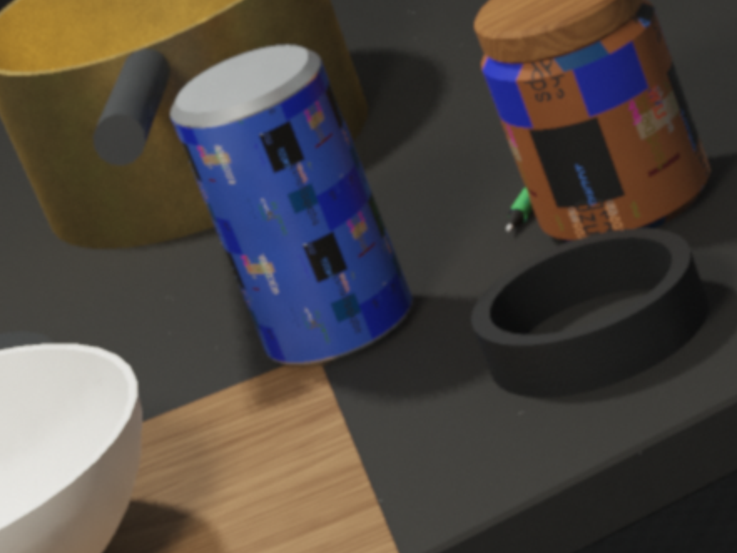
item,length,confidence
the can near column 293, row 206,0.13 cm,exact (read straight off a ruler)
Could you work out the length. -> It looks closer to 0.13 m, so I'd double-check that 0.13 cm.
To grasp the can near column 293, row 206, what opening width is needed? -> 0.06 m
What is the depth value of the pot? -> 1.92 m
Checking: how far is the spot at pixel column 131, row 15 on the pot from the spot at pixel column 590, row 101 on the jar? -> 0.4 m
